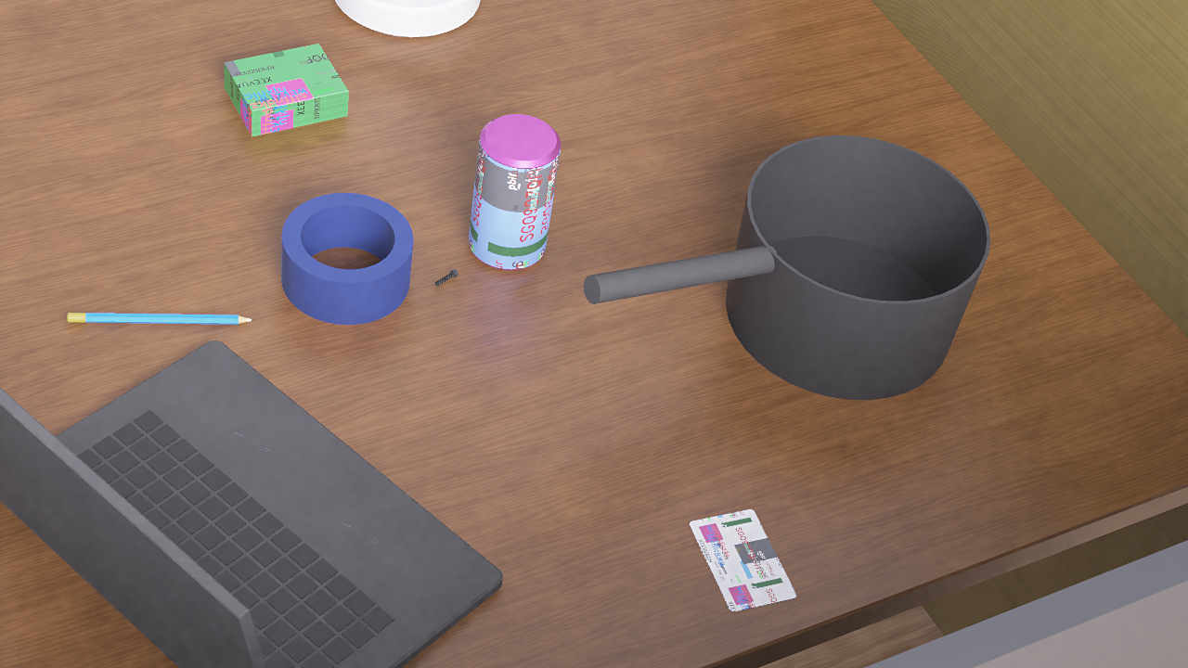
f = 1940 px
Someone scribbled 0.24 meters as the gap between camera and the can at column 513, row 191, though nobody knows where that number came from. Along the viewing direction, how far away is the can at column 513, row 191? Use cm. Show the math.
Real span ≈ 6.4 cm
Edge pixels: (474, 186), (553, 197)
Span in the image = √((553 − 474)² + (197 − 186)²) = 80 px
Depth = focal length × real span / span in the image = 1940 × 6.4 / 80 = 155.2 cm
